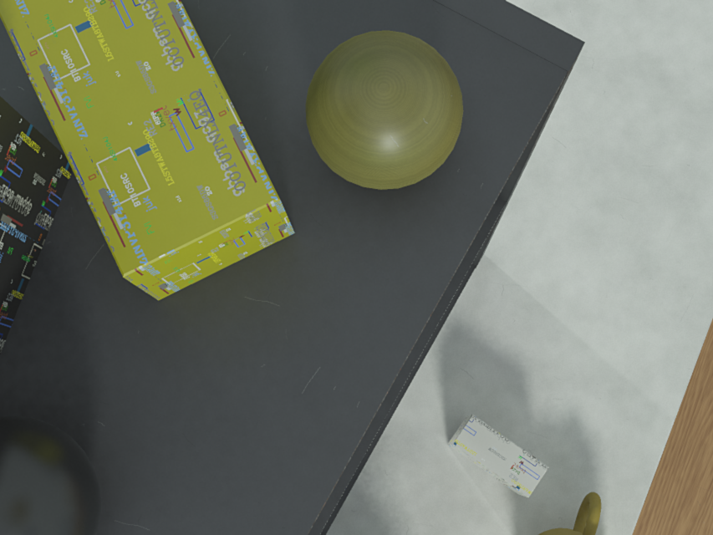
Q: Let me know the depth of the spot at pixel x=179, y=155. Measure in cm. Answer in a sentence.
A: The z-distance from the camera to the spot at pixel x=179, y=155 is 46.4 cm.
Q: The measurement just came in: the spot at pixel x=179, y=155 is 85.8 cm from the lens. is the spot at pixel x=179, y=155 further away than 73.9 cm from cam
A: yep
